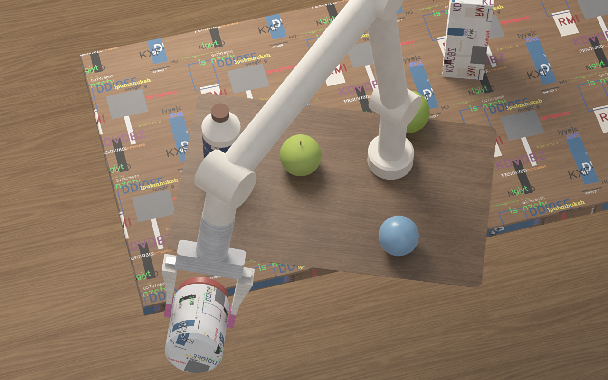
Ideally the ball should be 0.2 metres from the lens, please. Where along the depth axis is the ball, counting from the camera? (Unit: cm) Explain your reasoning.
Actual size: about 6.6 cm
Edges: (378, 235), (418, 235)
Apparent size = 418 - 378 = 40 px
Focal length: about 1810 px
Depth = focal length * actual size / apparent size = 1810 * 6.6 / 40 = 298.6 cm
